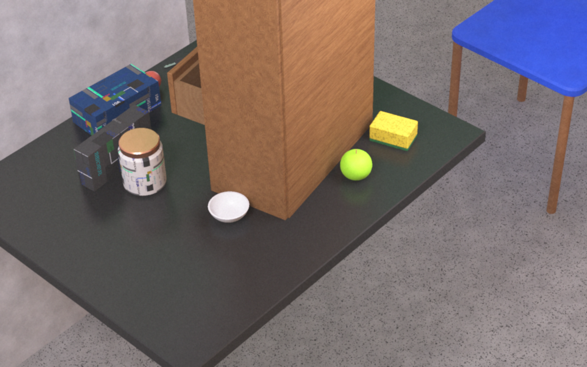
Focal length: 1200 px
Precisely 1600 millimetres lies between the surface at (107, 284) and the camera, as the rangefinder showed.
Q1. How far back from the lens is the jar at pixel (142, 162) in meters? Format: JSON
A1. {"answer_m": 1.68}

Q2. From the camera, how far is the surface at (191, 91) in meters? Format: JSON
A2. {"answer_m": 1.66}

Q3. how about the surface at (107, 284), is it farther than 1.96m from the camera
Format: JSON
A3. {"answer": false}

